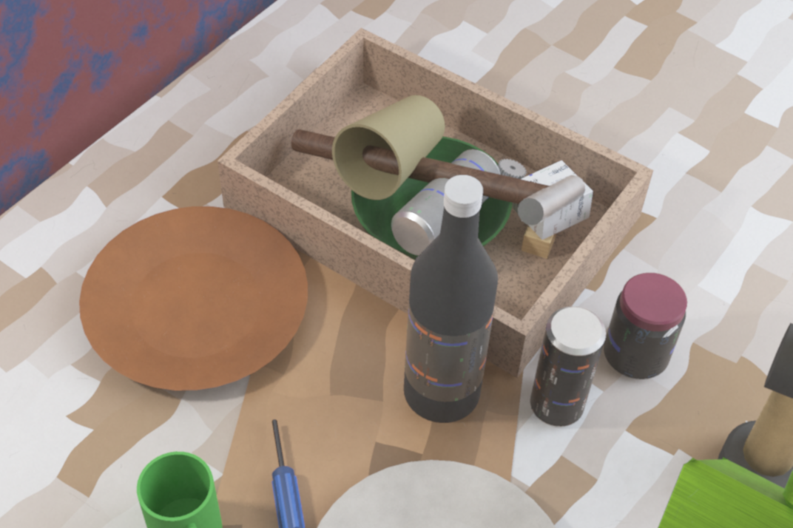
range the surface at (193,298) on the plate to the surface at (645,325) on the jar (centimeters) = 45.8
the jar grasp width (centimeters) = 6.4
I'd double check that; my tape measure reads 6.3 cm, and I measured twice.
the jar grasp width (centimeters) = 6.3
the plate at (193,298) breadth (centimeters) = 22.8
